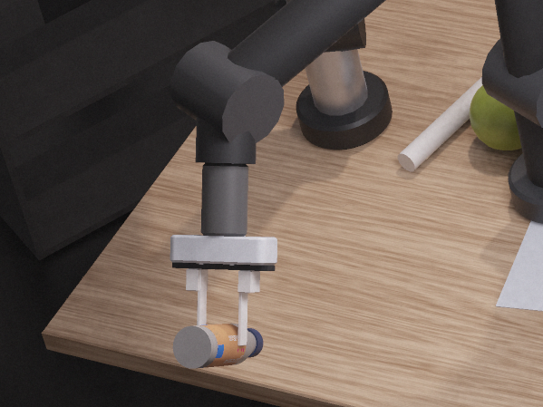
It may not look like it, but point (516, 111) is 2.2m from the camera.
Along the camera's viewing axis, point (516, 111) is 2.2m out.
